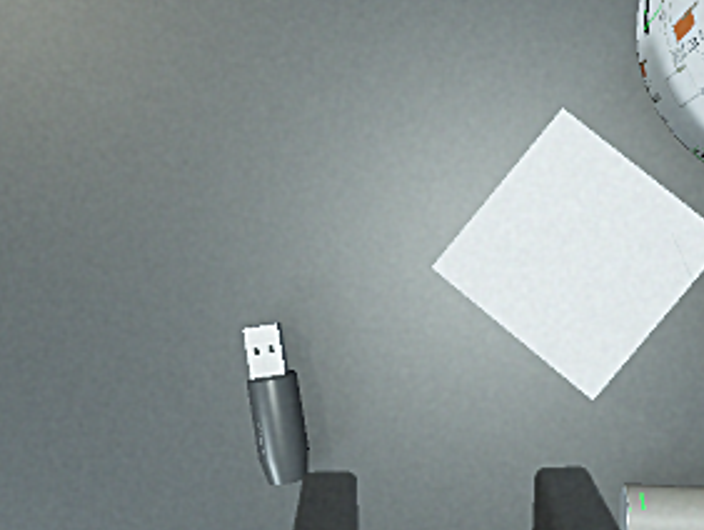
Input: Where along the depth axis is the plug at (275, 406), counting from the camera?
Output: 227 mm
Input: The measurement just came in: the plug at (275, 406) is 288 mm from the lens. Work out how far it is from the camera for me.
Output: 288 mm
